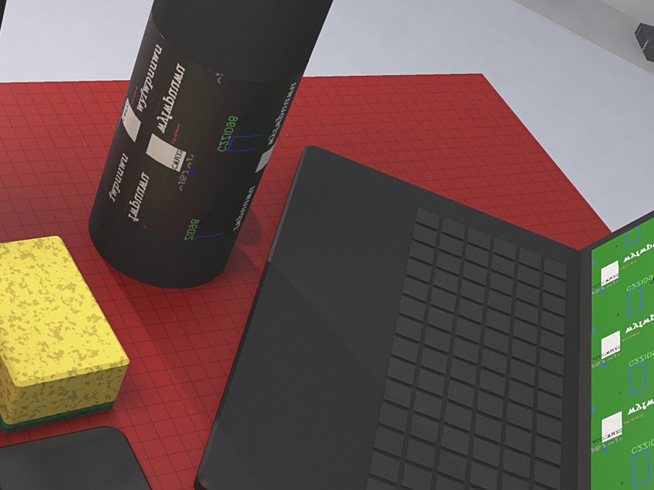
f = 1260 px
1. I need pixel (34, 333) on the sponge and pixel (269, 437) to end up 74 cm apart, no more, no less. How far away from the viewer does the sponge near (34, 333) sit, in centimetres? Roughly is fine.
63
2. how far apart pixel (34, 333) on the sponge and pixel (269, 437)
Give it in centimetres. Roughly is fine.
14
